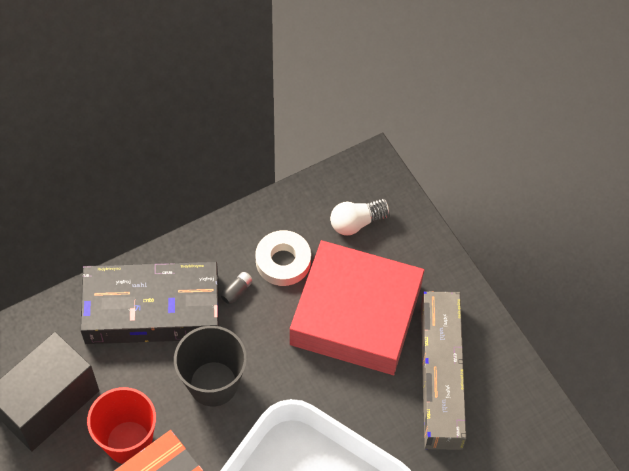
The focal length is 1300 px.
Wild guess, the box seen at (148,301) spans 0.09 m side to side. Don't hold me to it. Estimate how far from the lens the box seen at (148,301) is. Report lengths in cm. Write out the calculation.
Real size ≈ 9.5 cm
Endpoints: (148, 264), (150, 341)
Size in pixels = √((150 − 148)² + (341 − 264)²) = 77 px
Distance from the camera = focal length × real size ÷ size in pixels = 1300 × 9.5 ÷ 77 = 160.4 cm
